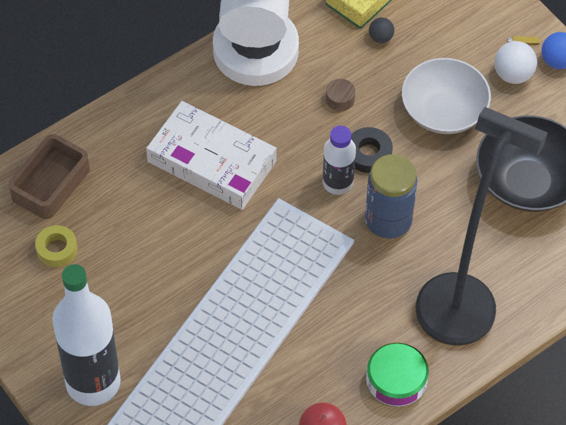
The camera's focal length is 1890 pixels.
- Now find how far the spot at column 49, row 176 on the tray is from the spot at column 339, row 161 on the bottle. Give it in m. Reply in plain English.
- Straight-line distance, the spot at column 339, row 161 on the bottle to the spot at column 49, row 176 on the tray: 0.43 m.
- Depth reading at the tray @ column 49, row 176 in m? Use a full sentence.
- The range from the camera to the tray @ column 49, row 176 is 2.8 m.
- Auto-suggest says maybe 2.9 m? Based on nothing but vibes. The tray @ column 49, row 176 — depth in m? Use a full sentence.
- The scene depth at the tray @ column 49, row 176 is 2.8 m.
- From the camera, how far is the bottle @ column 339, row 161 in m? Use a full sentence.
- Seen from the camera, the bottle @ column 339, row 161 lies at a depth of 2.71 m.
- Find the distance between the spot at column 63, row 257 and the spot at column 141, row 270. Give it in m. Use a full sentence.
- The distance from the spot at column 63, row 257 to the spot at column 141, row 270 is 0.11 m.
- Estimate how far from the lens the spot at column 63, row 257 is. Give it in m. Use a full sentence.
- The range from the camera to the spot at column 63, row 257 is 2.71 m.
